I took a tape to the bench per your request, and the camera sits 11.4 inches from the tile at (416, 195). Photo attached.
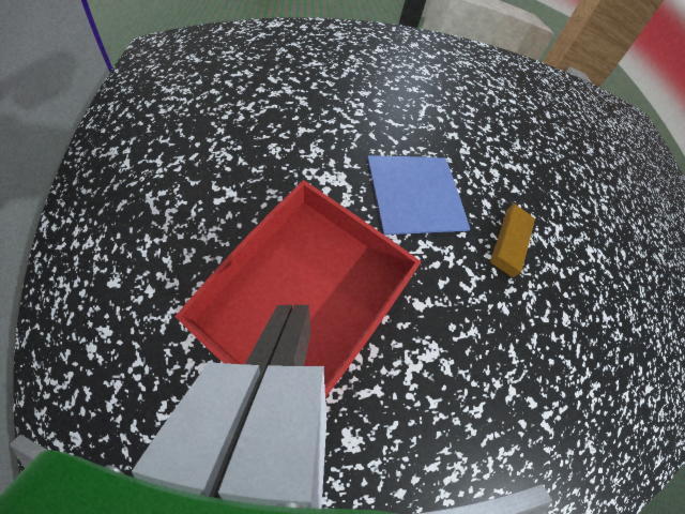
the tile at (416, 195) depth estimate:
11.4 inches
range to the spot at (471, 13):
45.5 inches
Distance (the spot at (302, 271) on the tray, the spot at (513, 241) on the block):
7.8 inches
